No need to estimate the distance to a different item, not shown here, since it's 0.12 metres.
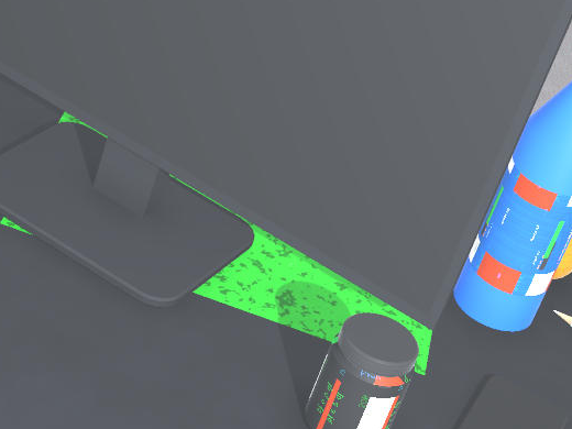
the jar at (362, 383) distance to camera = 1.41 metres
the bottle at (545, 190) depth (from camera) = 1.57 metres
